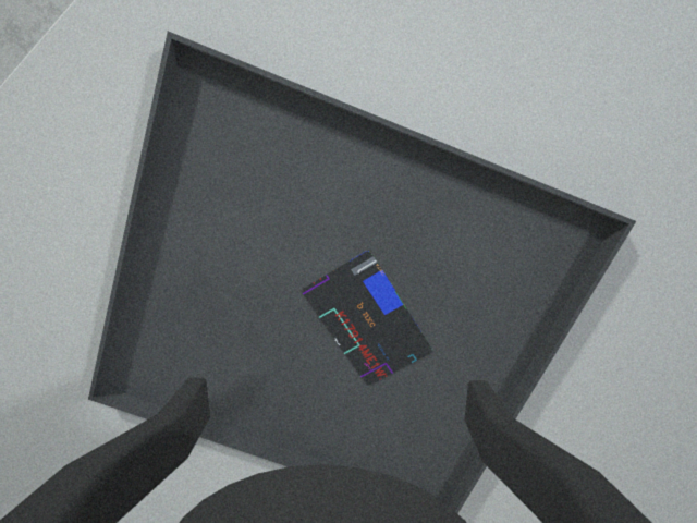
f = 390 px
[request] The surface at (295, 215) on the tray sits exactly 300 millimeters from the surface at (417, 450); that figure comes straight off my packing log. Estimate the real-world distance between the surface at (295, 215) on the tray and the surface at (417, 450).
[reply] 300 millimeters
